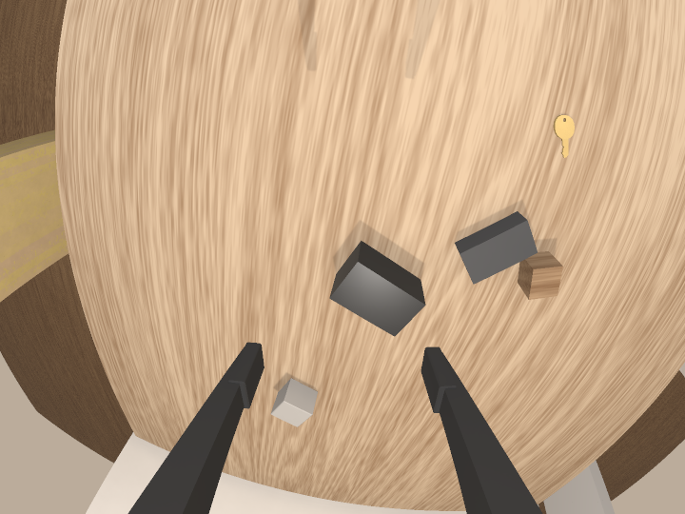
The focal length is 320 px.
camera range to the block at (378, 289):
11 inches.
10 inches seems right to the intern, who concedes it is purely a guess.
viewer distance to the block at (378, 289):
11 inches.
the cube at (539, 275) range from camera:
11 inches.
